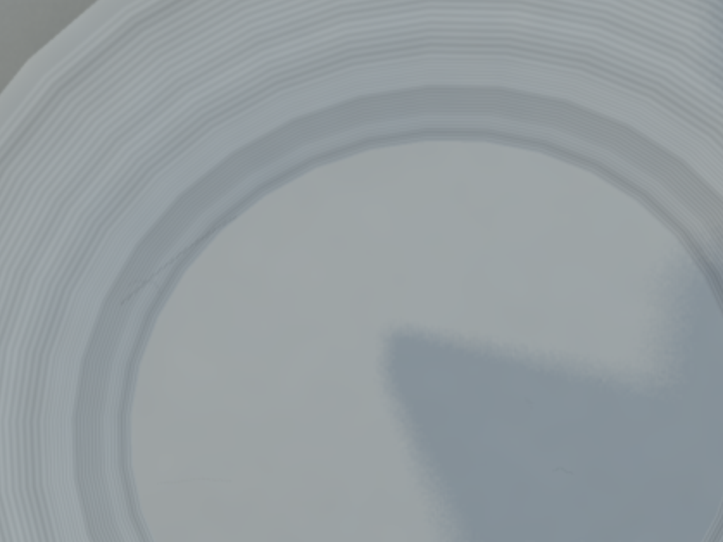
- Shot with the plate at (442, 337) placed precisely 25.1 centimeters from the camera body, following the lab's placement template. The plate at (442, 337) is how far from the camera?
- 25.1 centimeters.
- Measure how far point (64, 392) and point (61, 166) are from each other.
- Roughly 4.5 centimeters.
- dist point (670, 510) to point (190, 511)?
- Roughly 9.9 centimeters.
